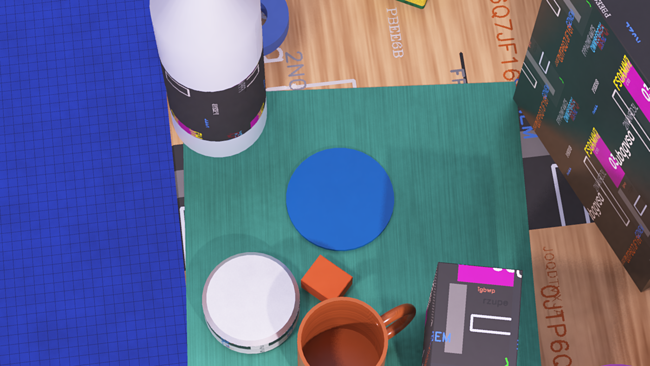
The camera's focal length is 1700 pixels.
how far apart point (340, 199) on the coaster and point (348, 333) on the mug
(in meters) That's roughly 0.12 m.
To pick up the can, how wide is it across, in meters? Maybe 0.08 m.
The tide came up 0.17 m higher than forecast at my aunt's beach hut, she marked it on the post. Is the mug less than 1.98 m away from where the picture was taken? Yes
